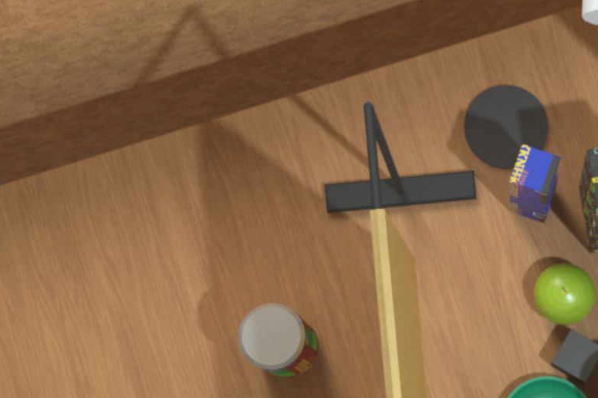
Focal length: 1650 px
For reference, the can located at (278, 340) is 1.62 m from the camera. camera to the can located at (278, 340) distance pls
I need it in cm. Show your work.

Depth ≈ 162.0 cm (as stated)
So the depth is 162.0 cm.
